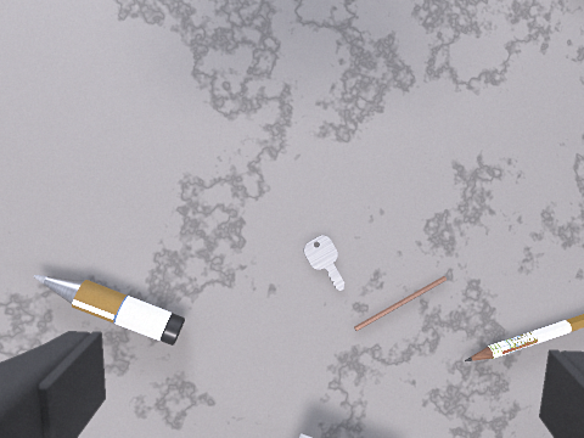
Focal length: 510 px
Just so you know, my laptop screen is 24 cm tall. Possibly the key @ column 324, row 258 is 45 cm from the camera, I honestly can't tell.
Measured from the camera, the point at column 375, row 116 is 34 cm away.
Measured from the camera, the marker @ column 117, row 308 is 30 cm away.
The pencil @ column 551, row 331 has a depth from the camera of 34 cm.
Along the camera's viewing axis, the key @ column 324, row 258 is 33 cm out.
